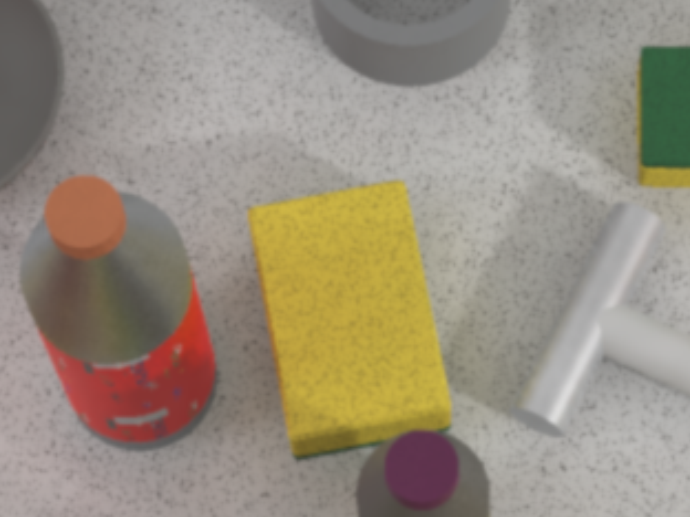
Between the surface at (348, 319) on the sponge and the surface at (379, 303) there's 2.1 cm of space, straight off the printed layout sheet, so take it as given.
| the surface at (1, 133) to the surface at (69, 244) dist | 34.7 cm |
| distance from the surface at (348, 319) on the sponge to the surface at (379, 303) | 2.1 cm |
